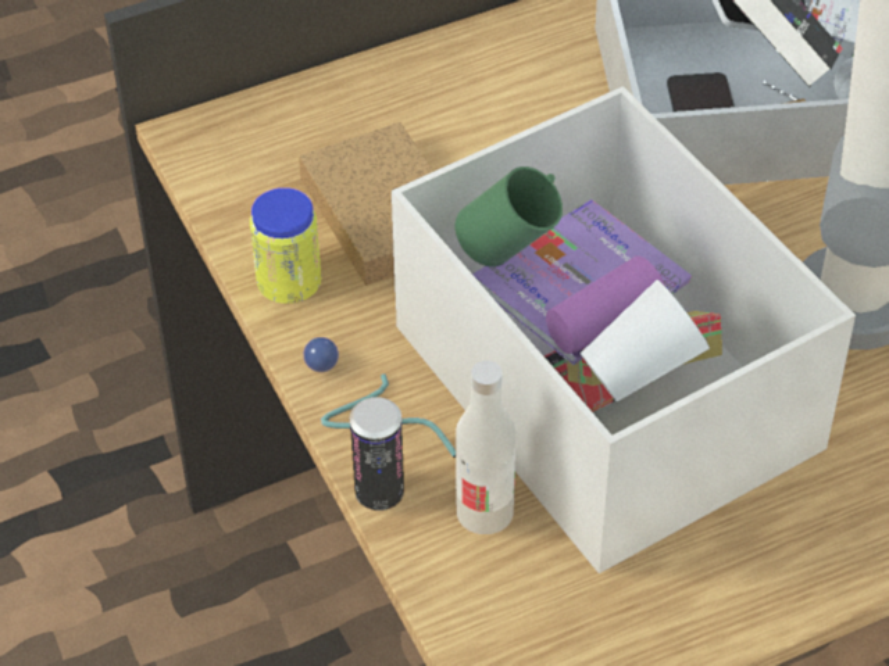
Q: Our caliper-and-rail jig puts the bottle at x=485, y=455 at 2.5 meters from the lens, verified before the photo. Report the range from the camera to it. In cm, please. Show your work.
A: Distance from the camera ≈ 250.0 cm (as stated)
So the depth is 250.0 cm.
